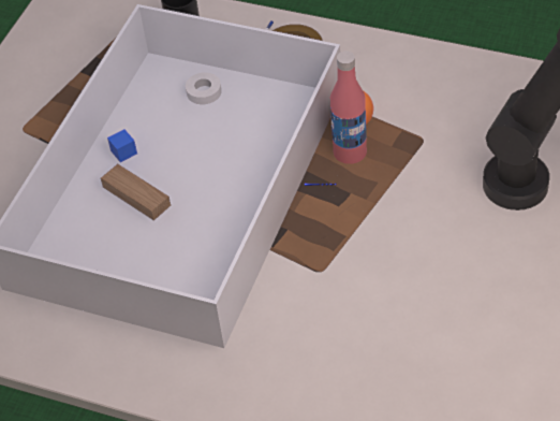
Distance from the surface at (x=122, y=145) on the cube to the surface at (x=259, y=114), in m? Measured in 3D, the distance from the surface at (x=122, y=145) on the cube to the surface at (x=259, y=114) is 0.26 m.
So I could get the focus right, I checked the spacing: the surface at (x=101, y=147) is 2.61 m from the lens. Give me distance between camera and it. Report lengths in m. The surface at (x=101, y=147) is at a depth of 2.61 m.
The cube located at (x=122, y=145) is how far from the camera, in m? The distance from the camera to the cube located at (x=122, y=145) is 2.56 m.
